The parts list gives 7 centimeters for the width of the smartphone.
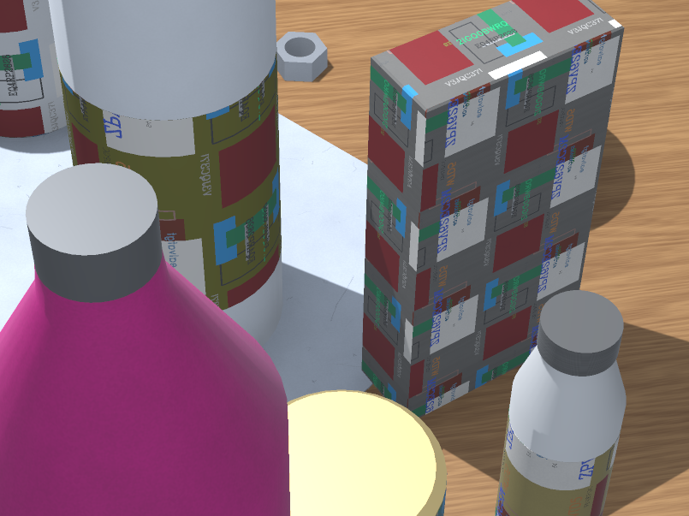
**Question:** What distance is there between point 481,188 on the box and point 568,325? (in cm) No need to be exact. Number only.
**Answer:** 8

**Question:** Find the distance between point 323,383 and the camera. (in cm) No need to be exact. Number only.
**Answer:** 74

